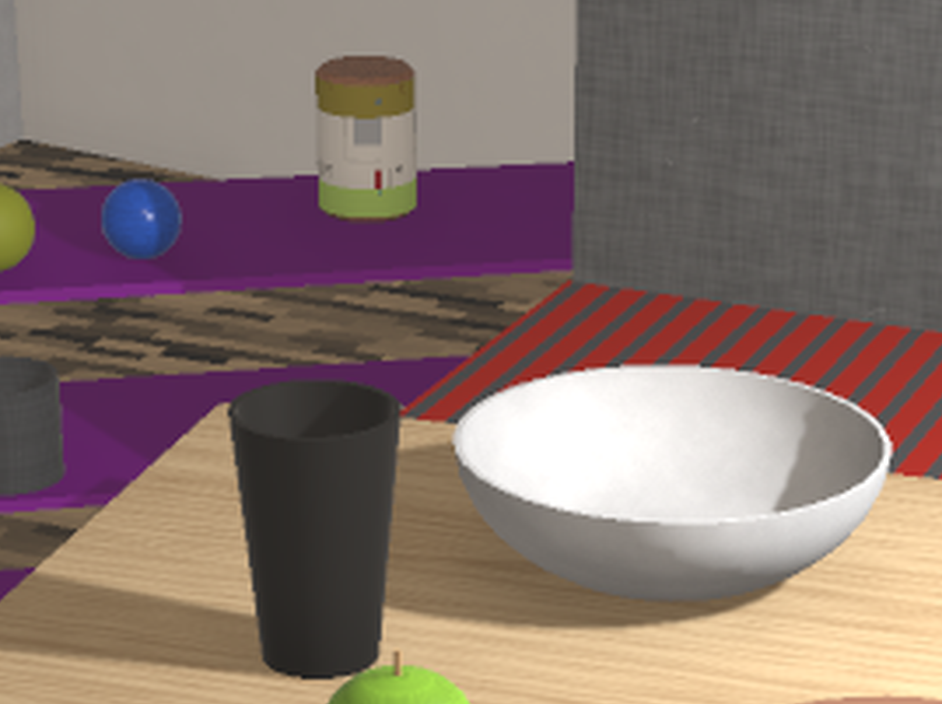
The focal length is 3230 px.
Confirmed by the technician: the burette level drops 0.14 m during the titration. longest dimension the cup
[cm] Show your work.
Distance from the camera ≈ 135.9 cm
Opposite edges: (315, 380), (315, 677)
Span in pixels = 677 - 380 = 297 px
Physical span = distance from the camera · span in pixels / focal length = 135.9 · 297 / 3230 = 12.5 cm
